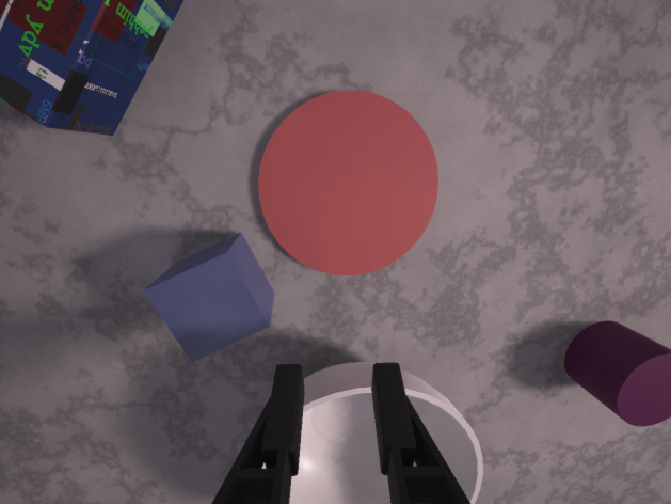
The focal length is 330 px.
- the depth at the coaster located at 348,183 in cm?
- 17.1 cm.
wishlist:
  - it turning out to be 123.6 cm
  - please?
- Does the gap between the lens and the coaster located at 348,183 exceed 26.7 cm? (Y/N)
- N.
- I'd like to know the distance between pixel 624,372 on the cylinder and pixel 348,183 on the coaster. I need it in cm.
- 19 cm.
